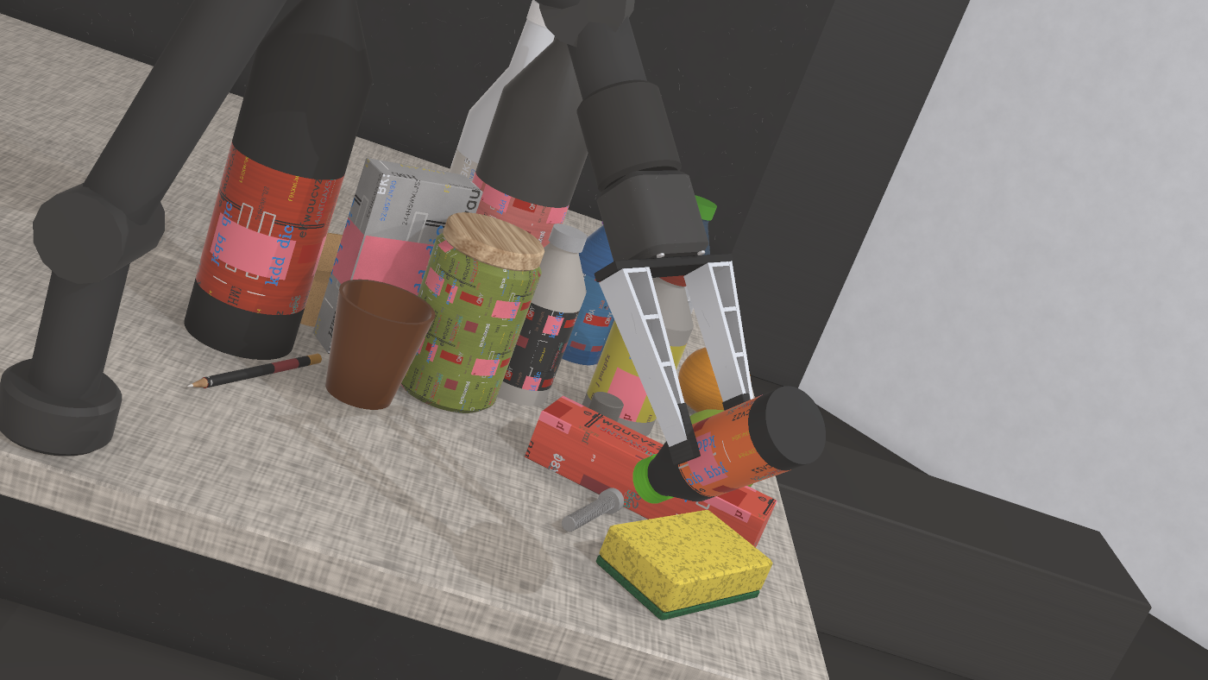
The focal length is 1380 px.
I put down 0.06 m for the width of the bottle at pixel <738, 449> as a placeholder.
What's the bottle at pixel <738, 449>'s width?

0.04 m

